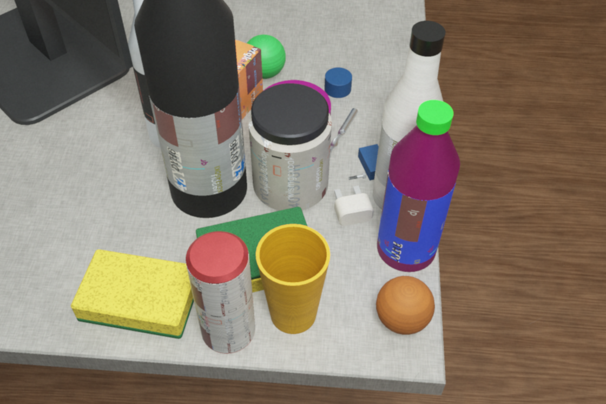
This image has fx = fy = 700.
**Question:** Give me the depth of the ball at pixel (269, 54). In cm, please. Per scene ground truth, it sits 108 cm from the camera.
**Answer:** 108

